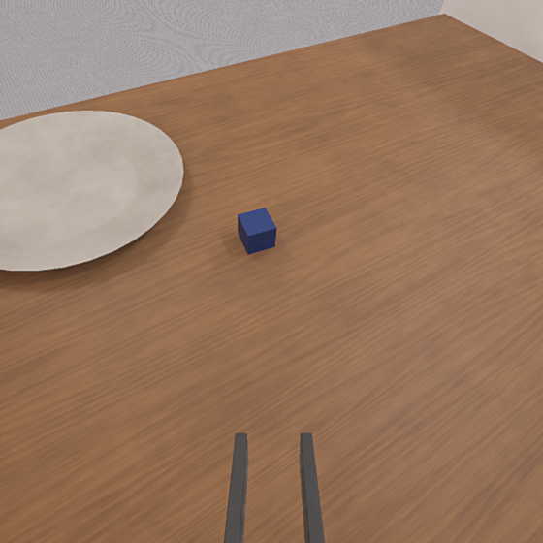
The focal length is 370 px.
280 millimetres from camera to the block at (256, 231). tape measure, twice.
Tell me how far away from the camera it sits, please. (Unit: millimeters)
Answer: 280 millimetres
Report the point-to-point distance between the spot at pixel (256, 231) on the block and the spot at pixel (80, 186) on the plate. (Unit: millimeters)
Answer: Approx. 169 millimetres
